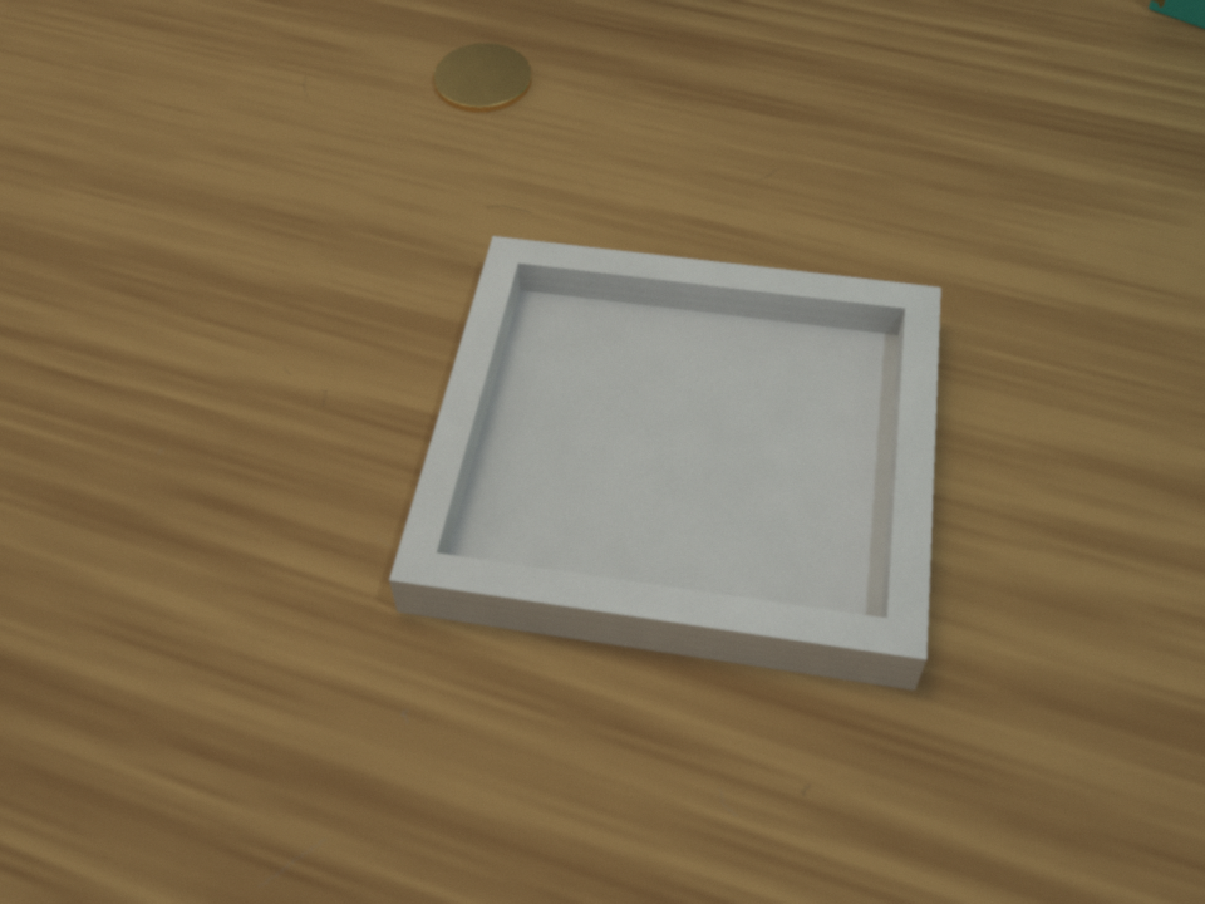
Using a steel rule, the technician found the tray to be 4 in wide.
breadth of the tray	4 in
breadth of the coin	1 in
